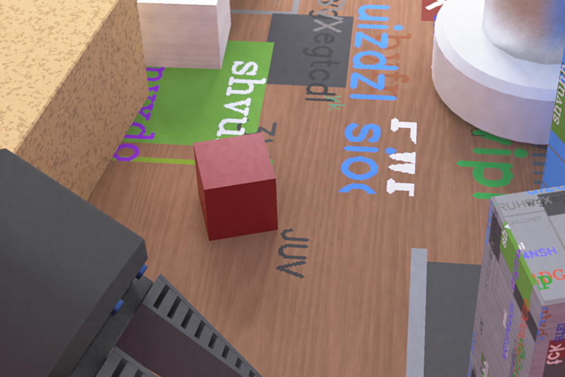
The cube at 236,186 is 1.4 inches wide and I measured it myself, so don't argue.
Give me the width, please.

1.4 inches.

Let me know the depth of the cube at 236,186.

Around 20.2 inches.

